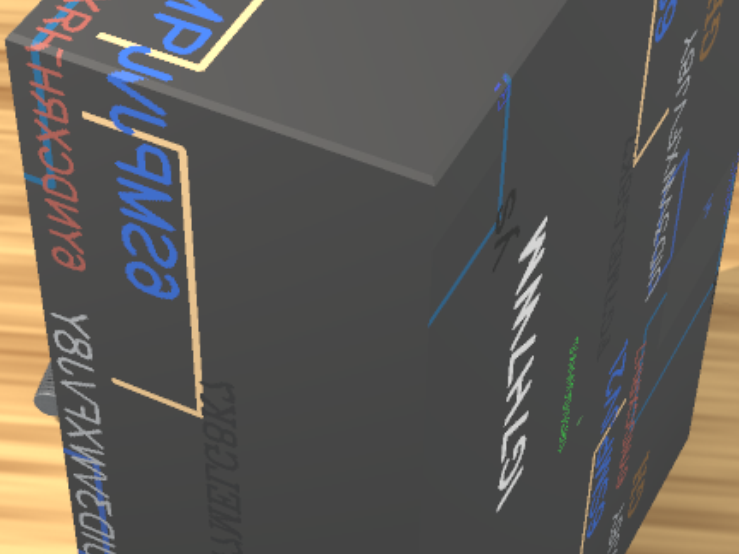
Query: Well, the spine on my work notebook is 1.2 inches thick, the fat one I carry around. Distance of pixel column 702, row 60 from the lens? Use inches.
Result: 14.9 inches
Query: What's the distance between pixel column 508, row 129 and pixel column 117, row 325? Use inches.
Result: 2.6 inches
